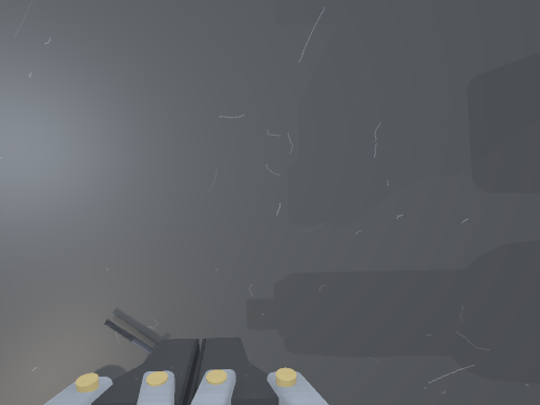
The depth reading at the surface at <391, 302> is 142 mm.
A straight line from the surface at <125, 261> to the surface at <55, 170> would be 43 mm long.
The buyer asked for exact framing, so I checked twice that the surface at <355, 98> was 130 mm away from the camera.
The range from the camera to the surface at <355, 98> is 130 mm.
